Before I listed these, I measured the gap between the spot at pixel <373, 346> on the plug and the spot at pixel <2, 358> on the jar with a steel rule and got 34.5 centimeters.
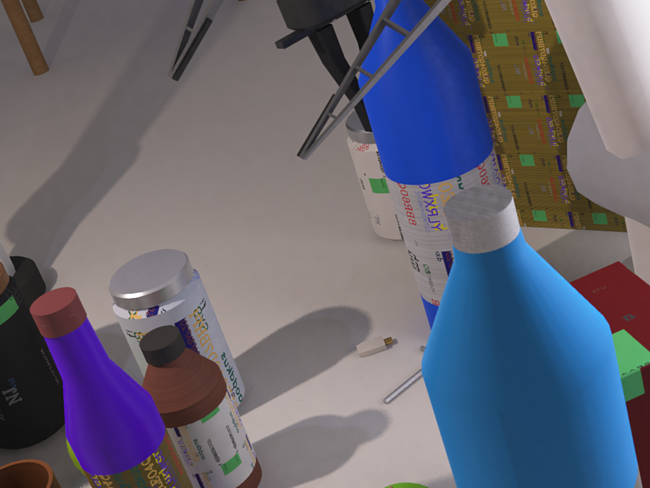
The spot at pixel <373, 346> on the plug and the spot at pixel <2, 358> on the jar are 34.5 centimeters apart.
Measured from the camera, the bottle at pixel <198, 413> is 88.8 centimeters away.
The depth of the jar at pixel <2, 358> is 104.6 centimeters.
